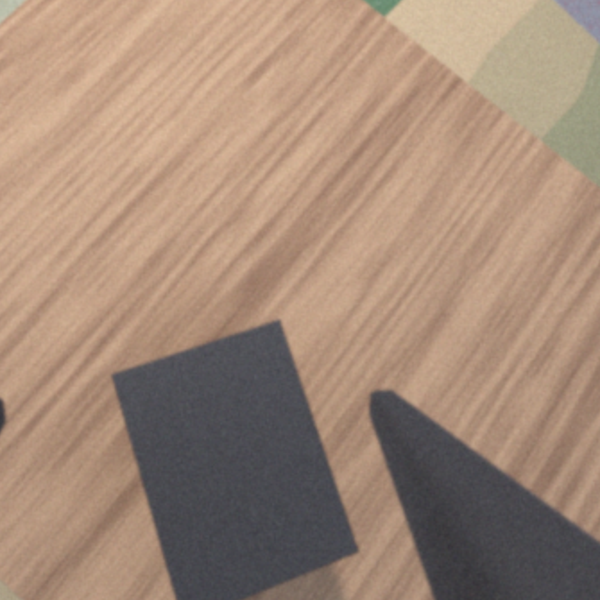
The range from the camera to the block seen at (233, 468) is 182 millimeters.
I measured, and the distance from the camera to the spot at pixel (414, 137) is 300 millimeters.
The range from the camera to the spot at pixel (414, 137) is 300 millimeters.
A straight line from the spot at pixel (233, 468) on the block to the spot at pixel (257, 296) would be 106 millimeters long.
